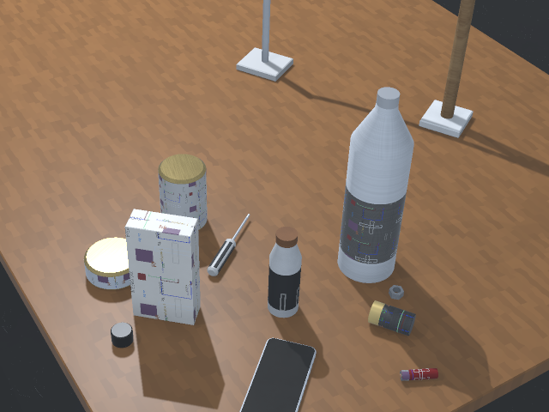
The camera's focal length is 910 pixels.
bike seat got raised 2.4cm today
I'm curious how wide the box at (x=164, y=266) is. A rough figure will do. The true width of the box at (x=164, y=266) is 10cm.
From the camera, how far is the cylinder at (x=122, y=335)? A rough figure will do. The camera sees the cylinder at (x=122, y=335) at a depth of 125cm.
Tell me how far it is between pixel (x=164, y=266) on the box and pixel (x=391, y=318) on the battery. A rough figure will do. Going straight from pixel (x=164, y=266) on the box to pixel (x=391, y=318) on the battery covers 33cm.
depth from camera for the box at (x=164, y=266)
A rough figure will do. The distance between the lens and the box at (x=164, y=266) is 123cm.
